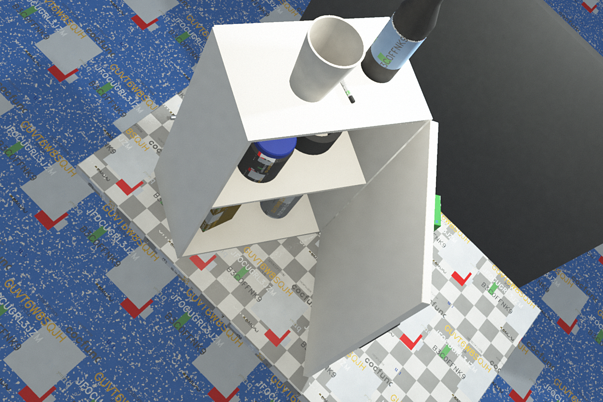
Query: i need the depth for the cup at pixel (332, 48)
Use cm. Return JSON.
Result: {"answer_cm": 113.4}
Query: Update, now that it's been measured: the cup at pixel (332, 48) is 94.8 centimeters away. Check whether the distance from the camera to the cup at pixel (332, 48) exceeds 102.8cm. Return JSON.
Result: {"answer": false}
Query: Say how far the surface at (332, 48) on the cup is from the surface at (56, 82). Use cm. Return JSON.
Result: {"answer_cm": 138.7}
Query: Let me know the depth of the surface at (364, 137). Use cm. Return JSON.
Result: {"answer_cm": 117.6}
